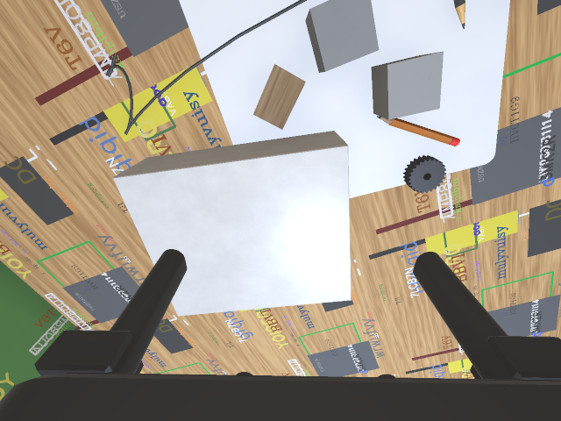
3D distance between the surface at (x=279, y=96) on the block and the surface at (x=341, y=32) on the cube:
81 millimetres
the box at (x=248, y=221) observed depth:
290 millimetres
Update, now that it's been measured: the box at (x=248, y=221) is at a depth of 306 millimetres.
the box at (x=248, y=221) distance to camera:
306 millimetres
